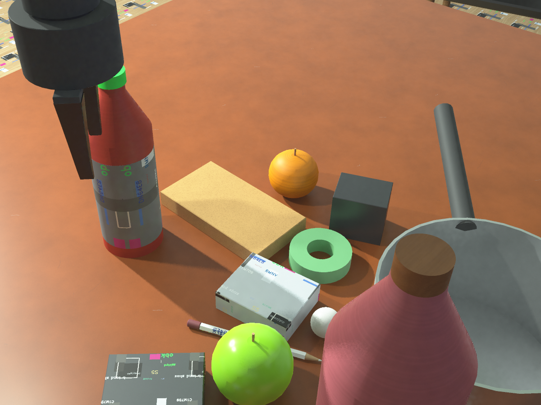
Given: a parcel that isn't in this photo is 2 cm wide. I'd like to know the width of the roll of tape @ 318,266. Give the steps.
Depth ≈ 73.5 cm
Endpoints: (289, 251), (350, 260)
Size in the image = √((350 - 289)² + (260 - 251)²) = 62 px
Focal length ≈ 650 px
Physical size = depth × size in the image / focal length = 73.5 × 62 / 650 = 7.0 cm
